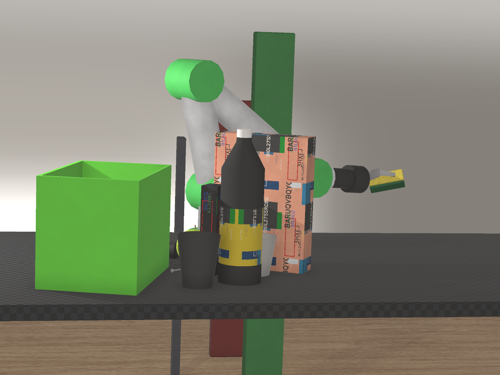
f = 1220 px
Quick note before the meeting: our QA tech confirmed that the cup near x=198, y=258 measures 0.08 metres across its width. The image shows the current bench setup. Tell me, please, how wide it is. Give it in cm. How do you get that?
True size: about 8.0 cm (your figure)
There's nothing to calculate: the width is 8.0 cm.
